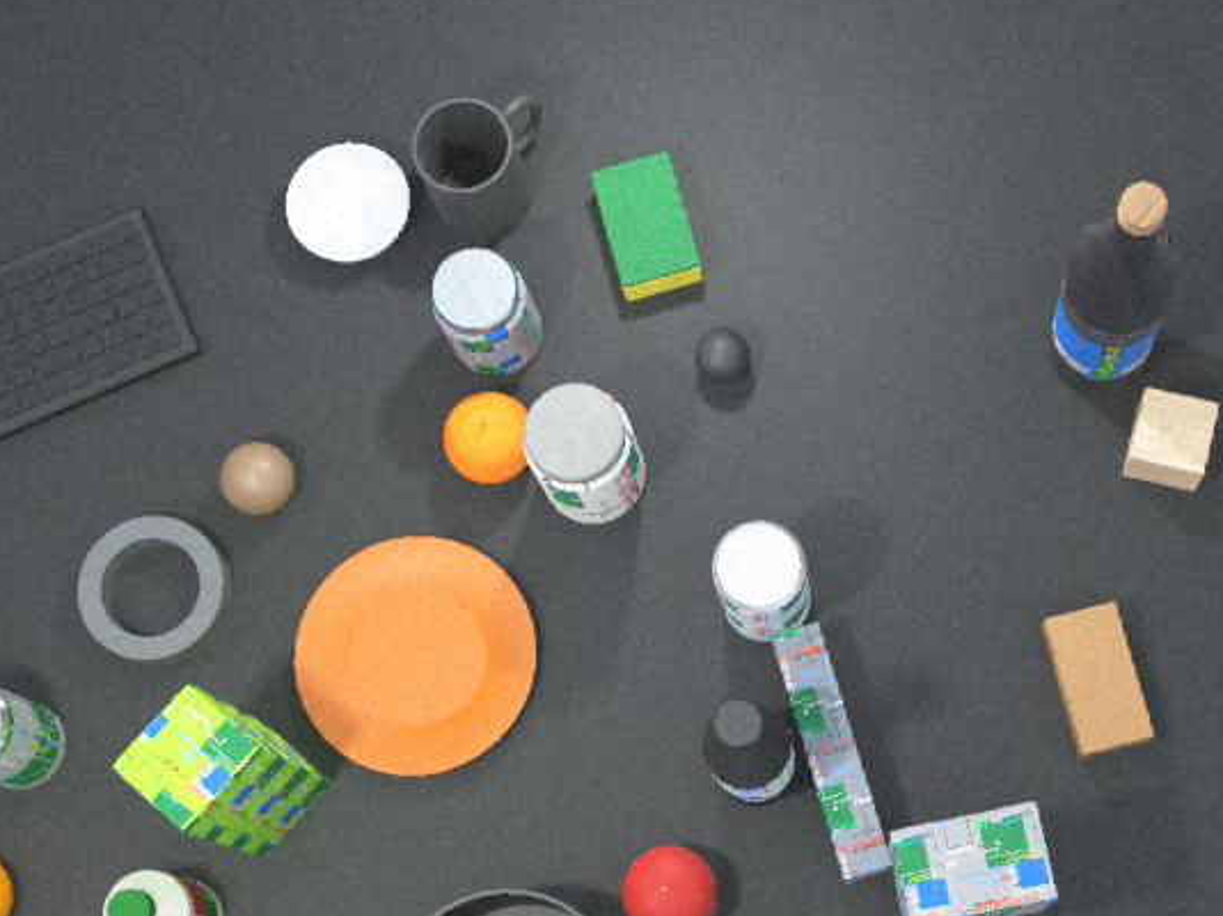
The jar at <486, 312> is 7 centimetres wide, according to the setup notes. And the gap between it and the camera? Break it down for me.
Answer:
True span: about 7.0 cm (given)
Edges: (445, 331), (525, 291)
Span in pixels = sqrt((525 - 445)^2 + (331 - 291)^2) = 89 px
Focal length: about 2250 px
Distance = focal length * true span / span in pixels = 2250 * 7.0 / 89 = 177.0 cm
